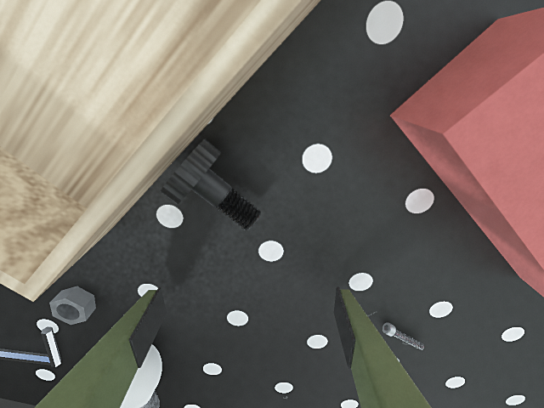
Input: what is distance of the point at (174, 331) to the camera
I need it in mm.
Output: I'd say 118 millimeters.
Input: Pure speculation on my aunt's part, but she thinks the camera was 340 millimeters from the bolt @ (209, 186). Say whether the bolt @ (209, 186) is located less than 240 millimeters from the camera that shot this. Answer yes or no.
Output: Yes
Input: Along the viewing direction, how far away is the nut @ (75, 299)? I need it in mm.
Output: The nut @ (75, 299) sits about 102 millimeters away.
